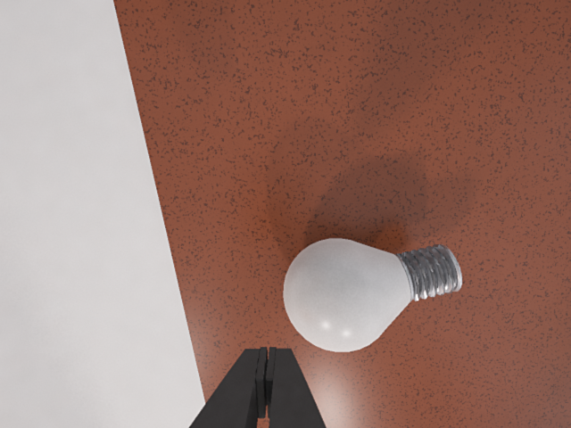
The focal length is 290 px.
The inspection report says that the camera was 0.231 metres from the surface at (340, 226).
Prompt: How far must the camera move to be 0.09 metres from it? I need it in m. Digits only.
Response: 0.141

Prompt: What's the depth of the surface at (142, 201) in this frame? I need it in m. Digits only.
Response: 0.224

